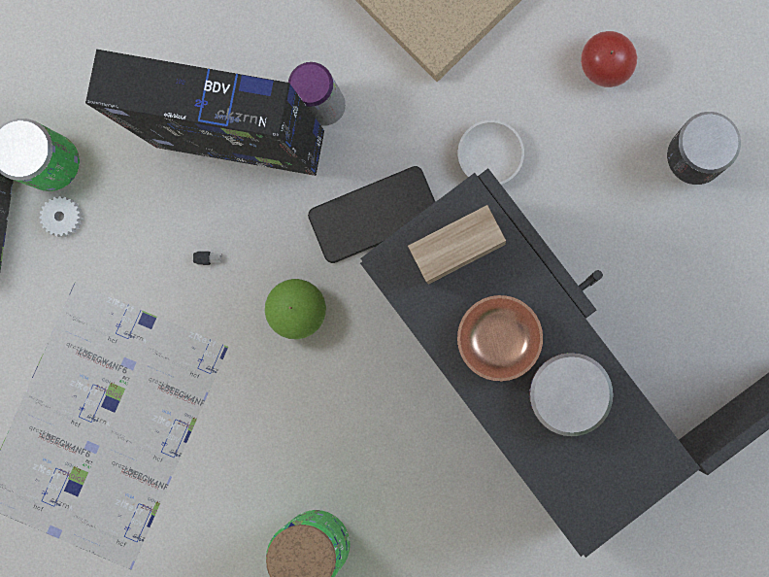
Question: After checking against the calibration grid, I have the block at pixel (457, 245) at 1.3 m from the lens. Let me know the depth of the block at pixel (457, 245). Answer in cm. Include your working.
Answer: Depth = 130.0 cm (your figure)
Answer: 130.0 cm
